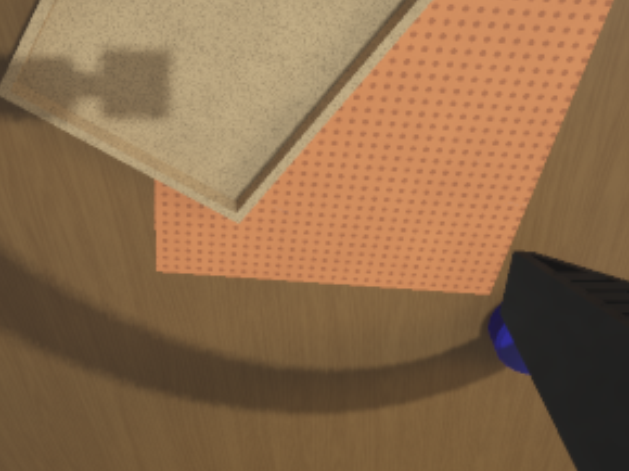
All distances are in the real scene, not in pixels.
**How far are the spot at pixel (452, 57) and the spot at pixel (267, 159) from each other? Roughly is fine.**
about 13 centimetres

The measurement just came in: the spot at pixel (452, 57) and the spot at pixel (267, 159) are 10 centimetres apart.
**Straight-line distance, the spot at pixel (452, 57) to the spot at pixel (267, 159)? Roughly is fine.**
10 centimetres

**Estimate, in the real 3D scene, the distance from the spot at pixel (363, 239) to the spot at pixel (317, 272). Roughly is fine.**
about 4 centimetres

